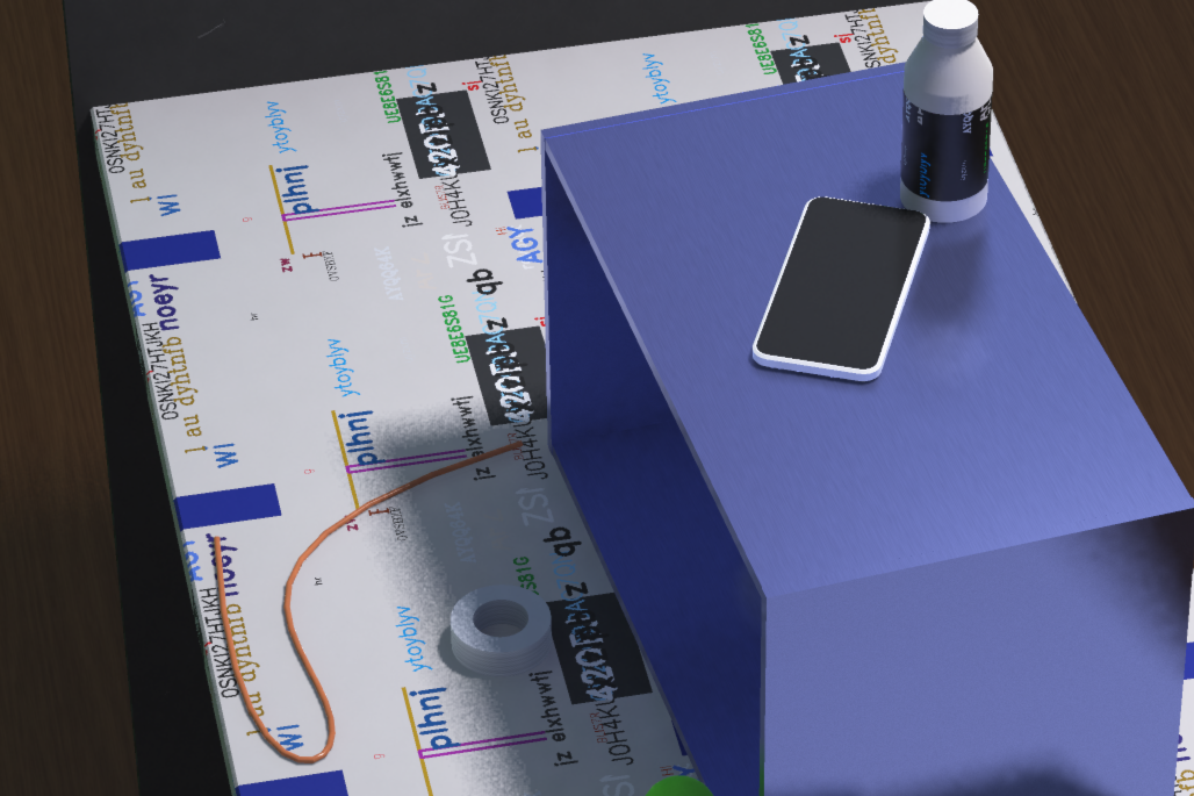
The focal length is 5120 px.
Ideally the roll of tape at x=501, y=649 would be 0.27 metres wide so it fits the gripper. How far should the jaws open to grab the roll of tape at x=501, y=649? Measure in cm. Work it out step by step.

Depth ≈ 293.1 cm
Endpoints: (451, 630), (551, 630)
Span in the image = 551 - 451 = 100 px
True span = depth * span in the image / focal length = 293.1 * 100 / 5120 = 5.7 cm
